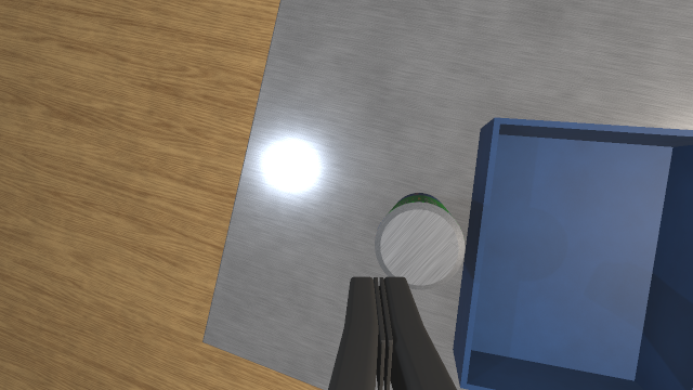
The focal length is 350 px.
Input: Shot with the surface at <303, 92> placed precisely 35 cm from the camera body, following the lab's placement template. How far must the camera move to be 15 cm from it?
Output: It works out to 20 cm.
